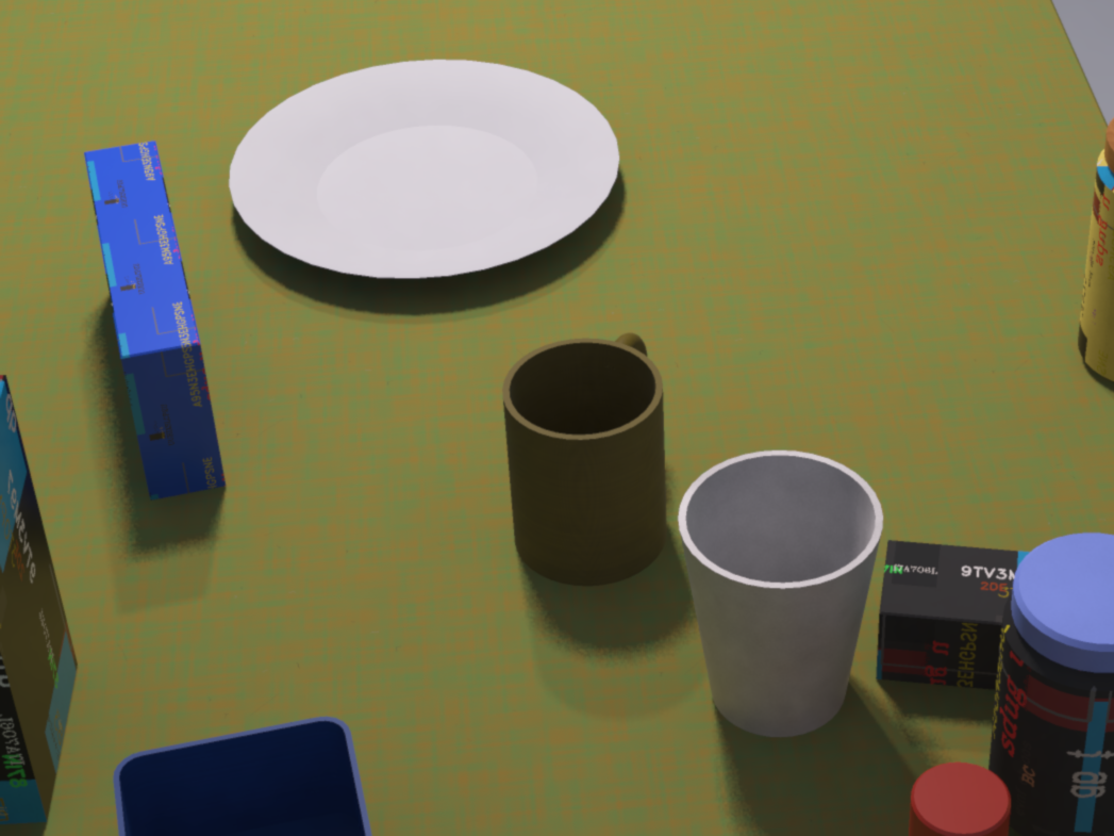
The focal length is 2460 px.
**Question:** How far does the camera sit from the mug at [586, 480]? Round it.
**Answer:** around 106 cm

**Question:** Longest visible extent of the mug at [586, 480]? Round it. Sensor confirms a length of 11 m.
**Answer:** About 11 cm, going by the photo. Is 11 m a typo?

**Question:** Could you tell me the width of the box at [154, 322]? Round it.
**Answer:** around 4 cm

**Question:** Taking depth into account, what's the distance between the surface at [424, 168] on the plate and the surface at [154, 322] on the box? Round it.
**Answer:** around 27 cm

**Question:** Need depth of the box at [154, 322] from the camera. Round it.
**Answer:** around 111 cm

